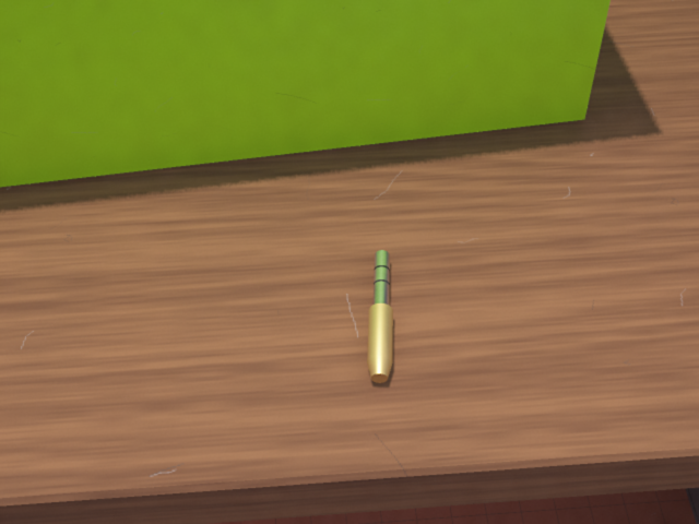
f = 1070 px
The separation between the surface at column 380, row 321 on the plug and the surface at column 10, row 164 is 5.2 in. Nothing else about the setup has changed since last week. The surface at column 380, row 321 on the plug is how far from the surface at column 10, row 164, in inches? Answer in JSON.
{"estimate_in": 5.2}

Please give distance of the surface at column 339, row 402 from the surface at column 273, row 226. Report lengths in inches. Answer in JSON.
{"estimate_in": 2.7}

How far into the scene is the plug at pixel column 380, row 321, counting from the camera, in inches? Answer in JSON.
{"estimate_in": 12}

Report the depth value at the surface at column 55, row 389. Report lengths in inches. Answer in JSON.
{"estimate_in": 11.7}

